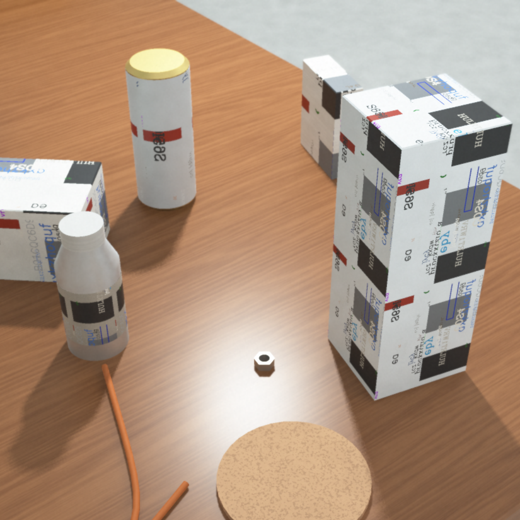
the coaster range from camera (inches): 22.6
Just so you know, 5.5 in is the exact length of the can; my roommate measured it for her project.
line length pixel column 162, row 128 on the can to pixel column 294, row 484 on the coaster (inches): 13.2
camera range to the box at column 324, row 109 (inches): 33
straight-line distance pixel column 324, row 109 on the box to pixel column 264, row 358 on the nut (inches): 11
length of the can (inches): 5.5
